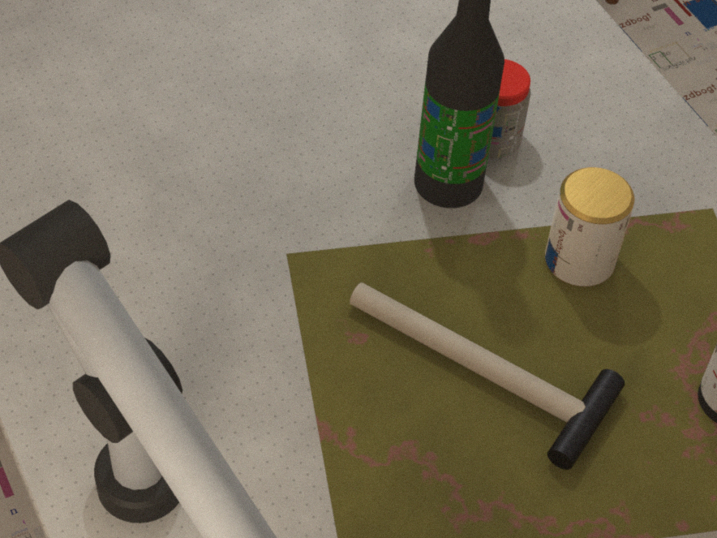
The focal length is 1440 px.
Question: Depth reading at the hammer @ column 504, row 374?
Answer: 1.4 m.

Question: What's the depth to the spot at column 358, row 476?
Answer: 1.35 m.

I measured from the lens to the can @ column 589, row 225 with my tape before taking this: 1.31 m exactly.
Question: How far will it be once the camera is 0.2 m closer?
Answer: 1.11 m.

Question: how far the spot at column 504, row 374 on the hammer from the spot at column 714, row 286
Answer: 0.25 m.

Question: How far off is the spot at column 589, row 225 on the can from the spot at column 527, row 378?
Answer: 0.15 m.

